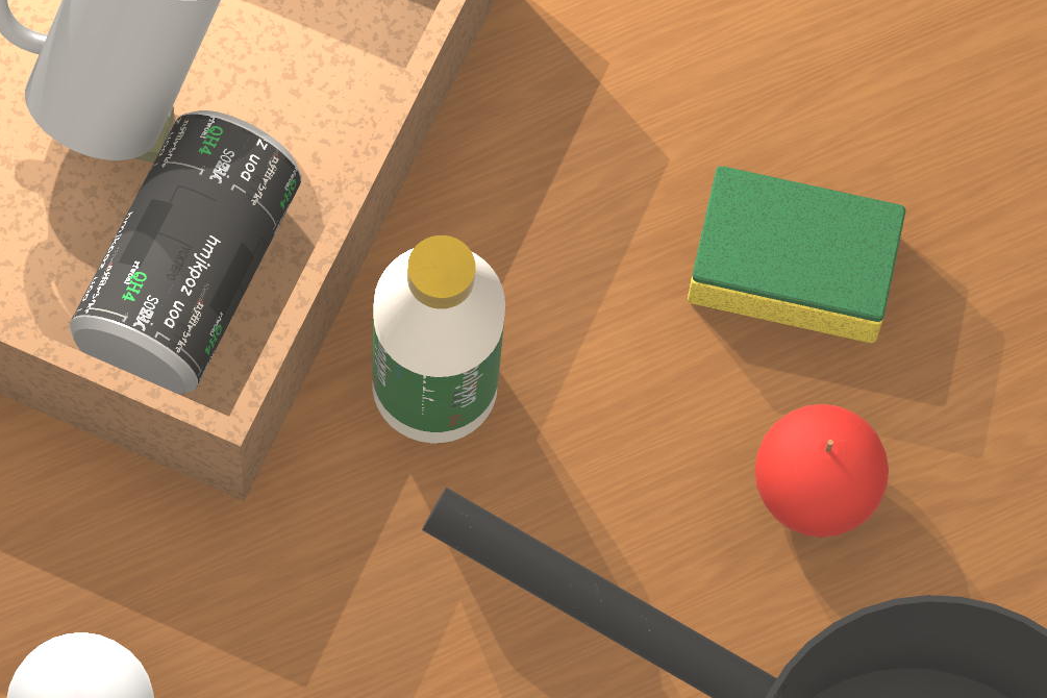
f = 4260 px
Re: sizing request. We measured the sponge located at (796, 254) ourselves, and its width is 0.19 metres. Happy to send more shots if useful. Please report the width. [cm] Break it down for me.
Real size = 19.0 cm (as stated)
So the width is 19.0 cm.
